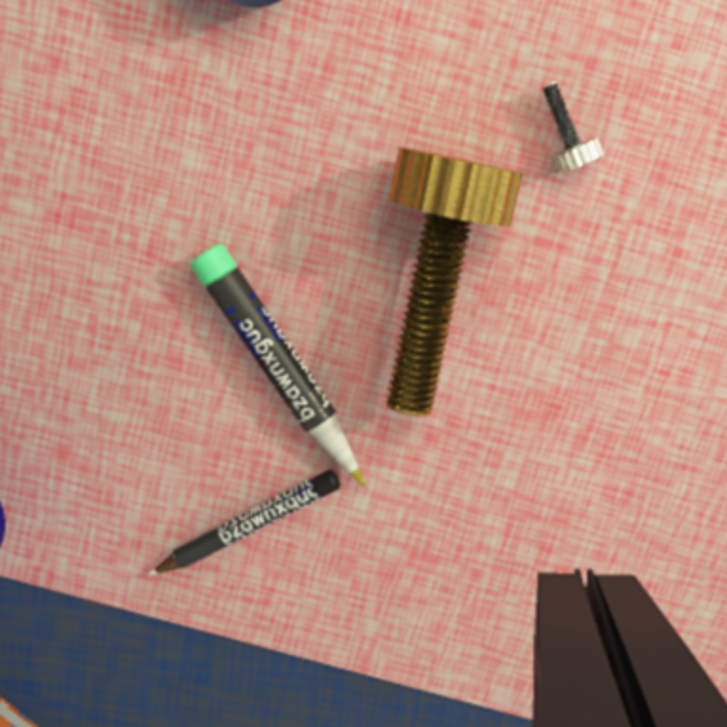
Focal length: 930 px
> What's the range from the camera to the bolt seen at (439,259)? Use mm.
roughly 356 mm
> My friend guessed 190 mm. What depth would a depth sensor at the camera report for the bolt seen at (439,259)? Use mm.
roughly 356 mm
